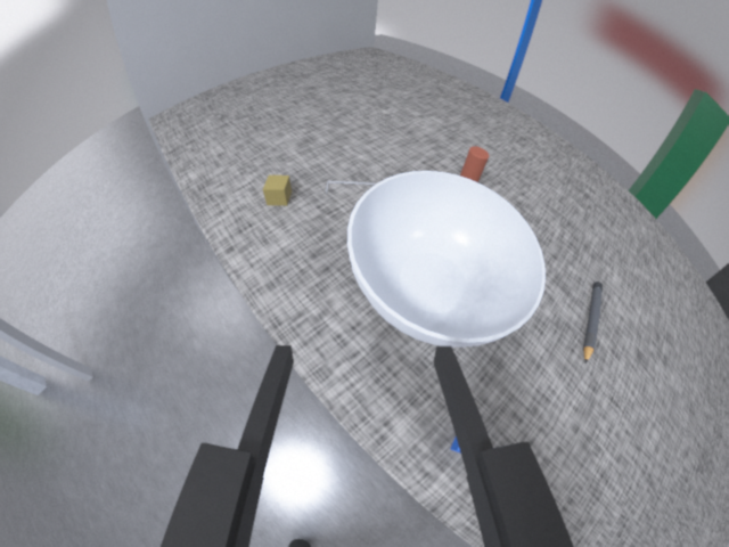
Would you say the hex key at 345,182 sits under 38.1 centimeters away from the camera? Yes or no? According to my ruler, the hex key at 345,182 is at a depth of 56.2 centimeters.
no
